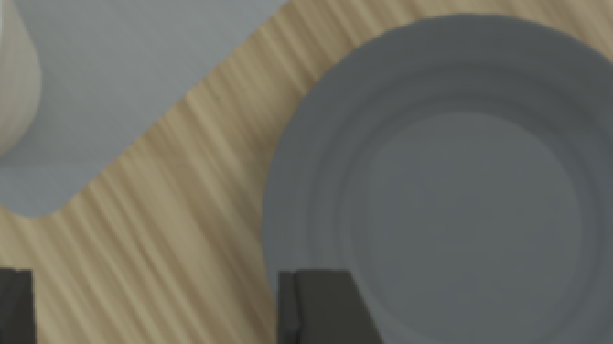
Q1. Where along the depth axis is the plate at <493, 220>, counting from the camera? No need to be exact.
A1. Approx. 32 cm.

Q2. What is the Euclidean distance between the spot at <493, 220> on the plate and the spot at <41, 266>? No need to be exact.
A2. Approx. 16 cm.

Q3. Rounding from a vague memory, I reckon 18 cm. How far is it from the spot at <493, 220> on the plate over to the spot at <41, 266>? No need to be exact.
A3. Approx. 16 cm.

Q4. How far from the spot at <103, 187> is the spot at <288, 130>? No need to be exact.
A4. Approx. 7 cm.

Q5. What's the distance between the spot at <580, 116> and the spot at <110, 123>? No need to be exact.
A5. Approx. 17 cm.

